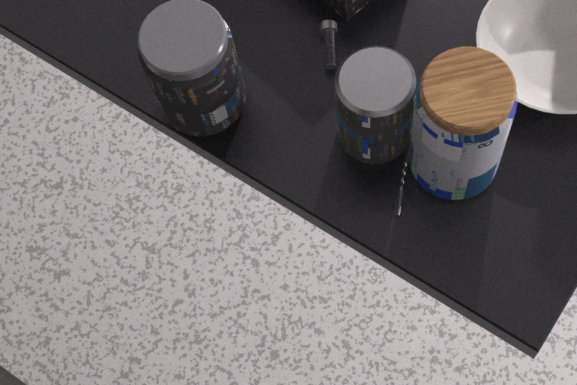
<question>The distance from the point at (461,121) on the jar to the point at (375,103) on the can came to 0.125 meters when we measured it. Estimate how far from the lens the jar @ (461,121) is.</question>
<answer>1.025 meters</answer>
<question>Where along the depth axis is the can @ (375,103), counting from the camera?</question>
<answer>1.109 meters</answer>
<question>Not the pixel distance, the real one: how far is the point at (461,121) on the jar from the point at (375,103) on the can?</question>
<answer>0.125 meters</answer>
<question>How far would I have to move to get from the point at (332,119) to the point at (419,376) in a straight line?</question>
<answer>1.026 meters</answer>
